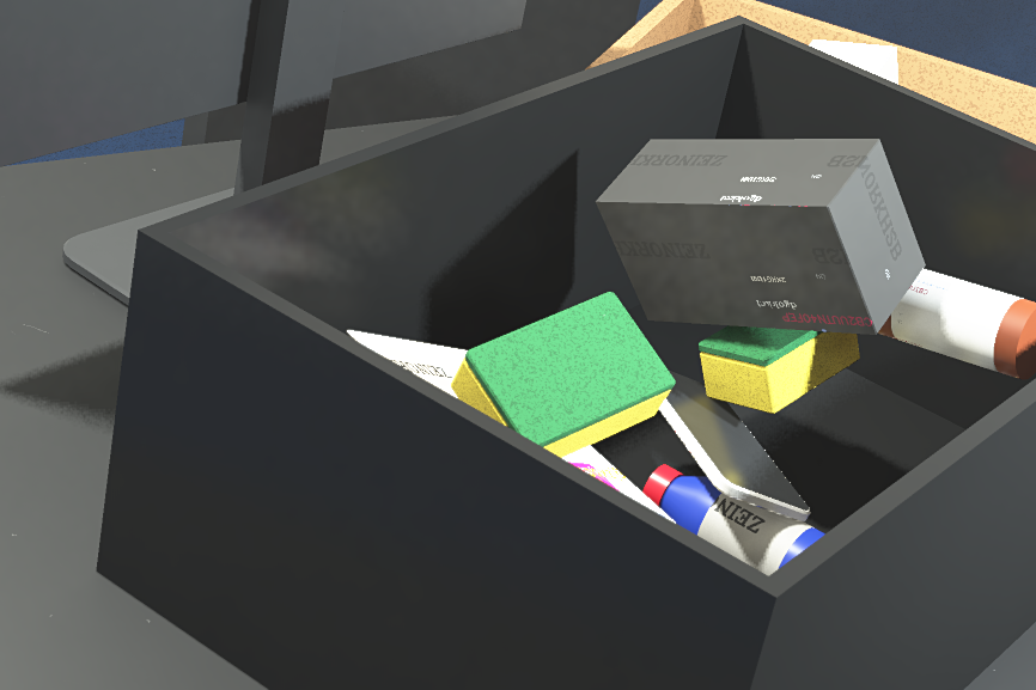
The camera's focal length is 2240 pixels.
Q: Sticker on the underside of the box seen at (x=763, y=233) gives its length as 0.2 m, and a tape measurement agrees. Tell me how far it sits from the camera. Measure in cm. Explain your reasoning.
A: Physical size: about 20.0 cm (from the question)
Edges: (610, 236), (914, 236)
Apparent size = 914 - 610 = 304 px
Distance = focal length * physical size / apparent size = 2240 * 20.0 / 304 = 147.4 cm
